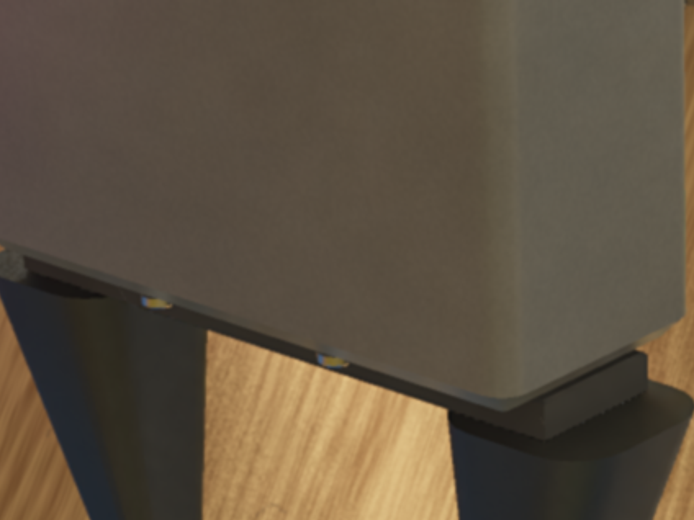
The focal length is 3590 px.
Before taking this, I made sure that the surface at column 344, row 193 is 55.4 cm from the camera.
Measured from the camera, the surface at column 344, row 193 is 55.4 cm away.
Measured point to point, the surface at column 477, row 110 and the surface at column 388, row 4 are 2.2 cm apart.
